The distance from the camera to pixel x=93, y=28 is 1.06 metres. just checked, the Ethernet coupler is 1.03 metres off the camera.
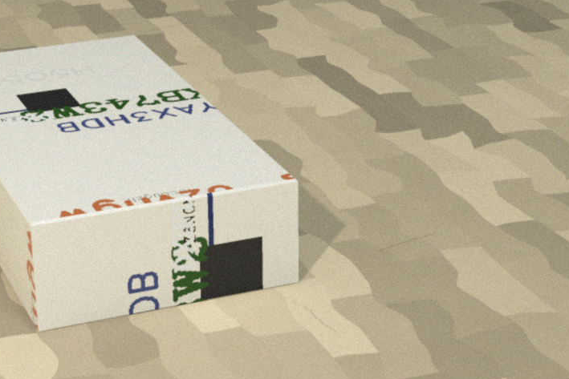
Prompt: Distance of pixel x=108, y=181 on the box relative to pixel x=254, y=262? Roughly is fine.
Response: Straight line: 0.07 metres.

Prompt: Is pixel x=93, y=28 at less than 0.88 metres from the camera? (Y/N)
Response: N

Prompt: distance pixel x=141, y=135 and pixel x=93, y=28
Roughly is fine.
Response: 0.35 metres

